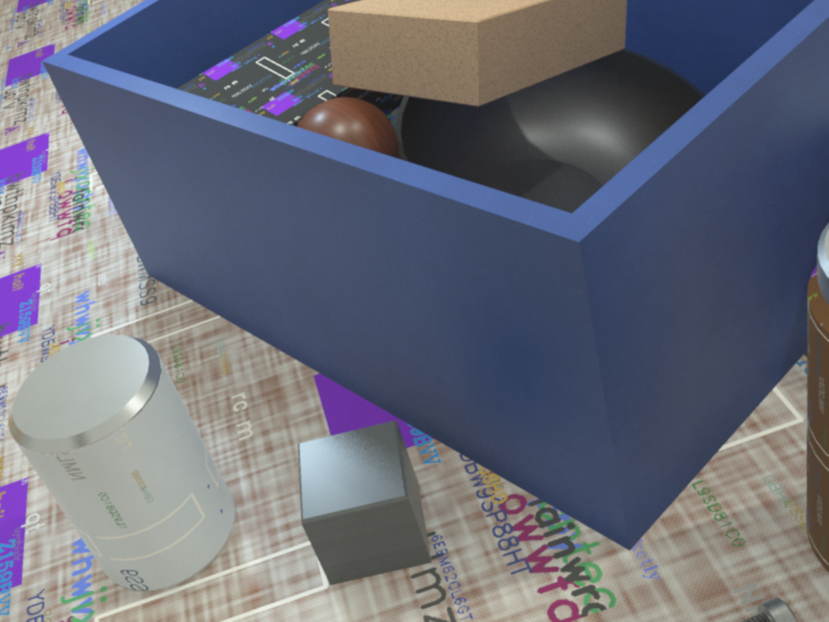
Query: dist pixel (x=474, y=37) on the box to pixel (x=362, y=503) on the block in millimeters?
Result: 224
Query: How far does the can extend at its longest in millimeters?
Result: 125
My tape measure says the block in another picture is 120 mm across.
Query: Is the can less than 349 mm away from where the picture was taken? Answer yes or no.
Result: No
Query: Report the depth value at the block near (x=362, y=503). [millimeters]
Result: 442
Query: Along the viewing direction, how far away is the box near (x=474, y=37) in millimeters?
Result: 483
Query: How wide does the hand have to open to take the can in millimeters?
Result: 71
